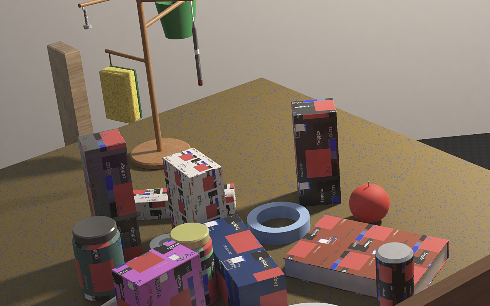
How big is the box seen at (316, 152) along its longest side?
about 19 cm

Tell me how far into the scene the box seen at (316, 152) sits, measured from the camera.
about 175 cm

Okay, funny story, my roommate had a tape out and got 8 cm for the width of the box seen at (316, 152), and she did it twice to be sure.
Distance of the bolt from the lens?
about 185 cm

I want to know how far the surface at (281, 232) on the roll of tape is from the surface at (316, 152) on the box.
about 18 cm

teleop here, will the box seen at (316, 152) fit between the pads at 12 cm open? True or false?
true

